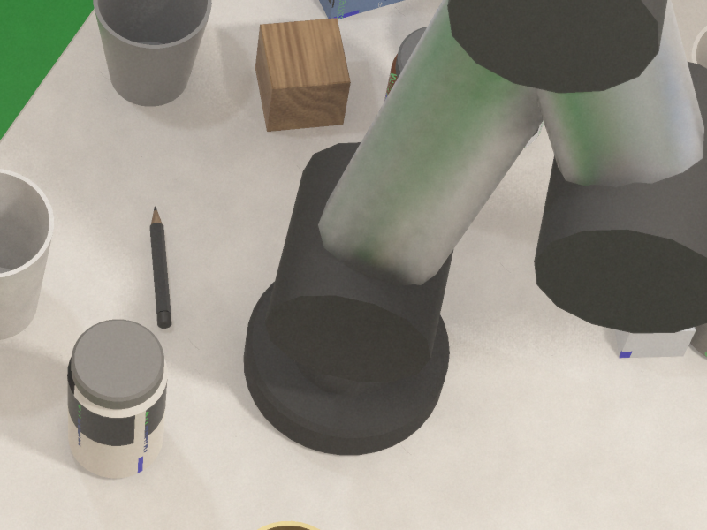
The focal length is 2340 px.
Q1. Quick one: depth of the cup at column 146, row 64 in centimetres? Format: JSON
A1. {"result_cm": 164}

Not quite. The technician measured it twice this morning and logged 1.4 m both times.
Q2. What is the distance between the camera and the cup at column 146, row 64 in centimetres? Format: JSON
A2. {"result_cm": 140}

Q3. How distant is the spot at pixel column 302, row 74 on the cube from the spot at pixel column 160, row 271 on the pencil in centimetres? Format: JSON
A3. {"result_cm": 15}

